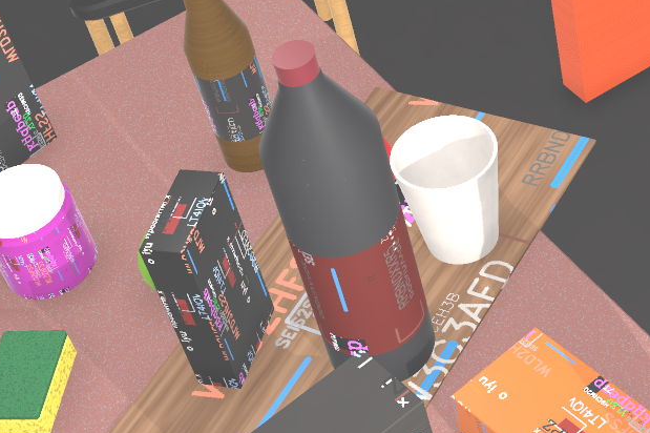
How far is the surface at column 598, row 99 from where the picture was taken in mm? 2644
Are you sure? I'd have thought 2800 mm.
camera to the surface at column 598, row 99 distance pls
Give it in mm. 2644
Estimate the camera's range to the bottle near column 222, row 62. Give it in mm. 1323
